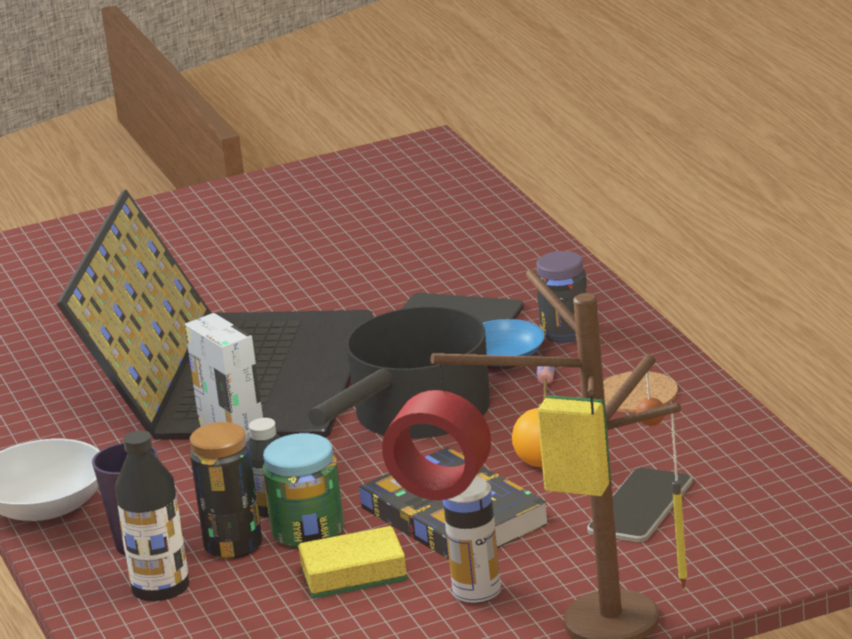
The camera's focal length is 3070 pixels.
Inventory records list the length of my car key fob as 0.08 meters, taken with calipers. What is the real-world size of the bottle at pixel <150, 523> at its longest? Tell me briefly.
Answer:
Roughly 0.2 meters at its longest.
